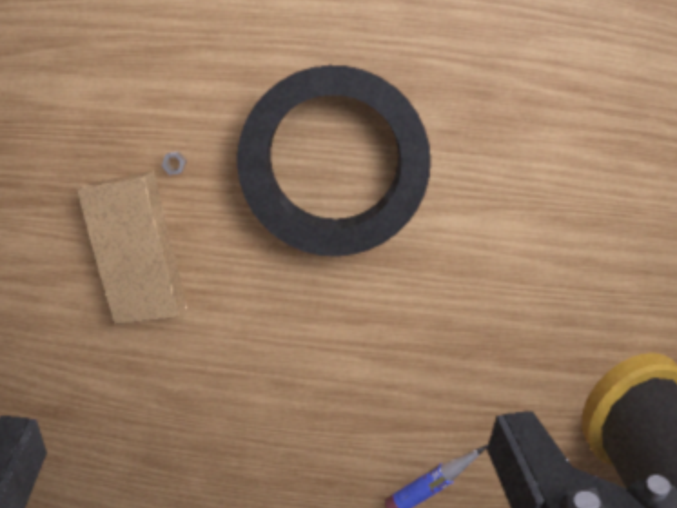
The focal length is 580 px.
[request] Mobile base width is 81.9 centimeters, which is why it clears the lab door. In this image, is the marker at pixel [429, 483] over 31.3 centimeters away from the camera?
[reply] Yes
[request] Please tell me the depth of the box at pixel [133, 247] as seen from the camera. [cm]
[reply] 33.9 centimeters
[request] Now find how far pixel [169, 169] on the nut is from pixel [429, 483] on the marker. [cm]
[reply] 28.4 centimeters
